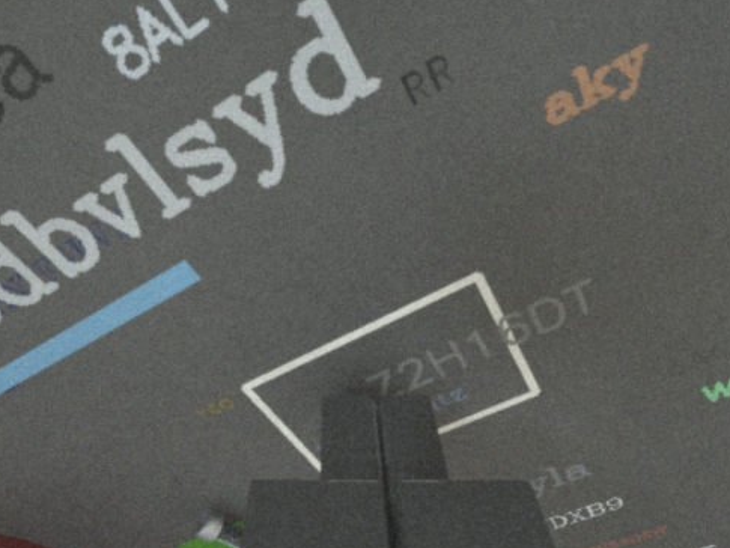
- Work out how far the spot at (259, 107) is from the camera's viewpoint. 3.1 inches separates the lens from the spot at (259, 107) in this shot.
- The depth is 3.1 inches.
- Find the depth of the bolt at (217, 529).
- The depth is 4.8 inches.
